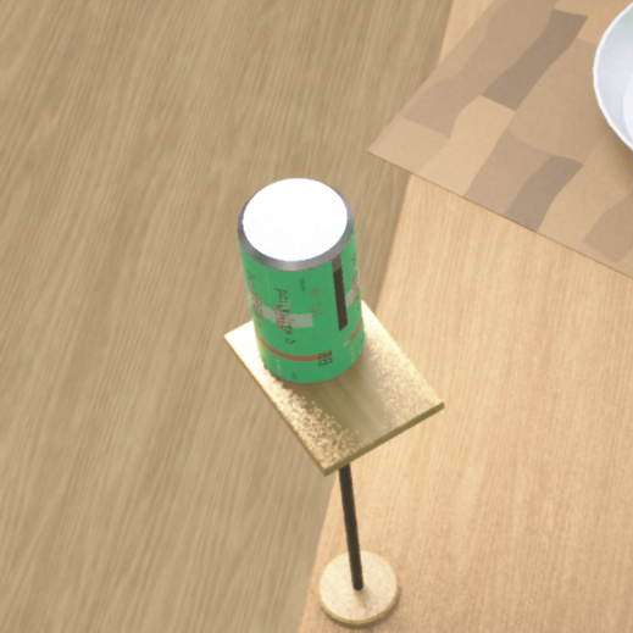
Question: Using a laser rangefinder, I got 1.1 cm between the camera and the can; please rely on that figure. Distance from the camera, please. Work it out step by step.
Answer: 1.1 cm can't be right, so I'll go by the picture.
True size ≈ 6.3 cm
Endpoints: (248, 290), (357, 272)
Apparent size = sqrt((357 - 248)^2 + (290 - 272)^2) = 110 px
Focal length ≈ 1990 px
Distance from the camera = focal length * true size / apparent size = 1990 * 6.3 / 110 = 114.0 cm
